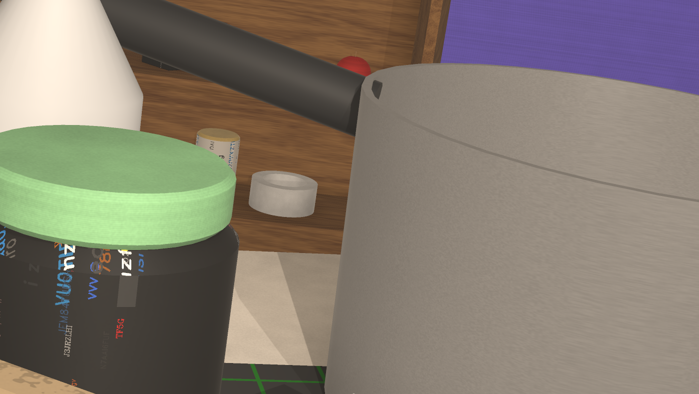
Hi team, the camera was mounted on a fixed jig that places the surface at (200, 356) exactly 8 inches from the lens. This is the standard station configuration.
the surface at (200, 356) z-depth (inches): 8
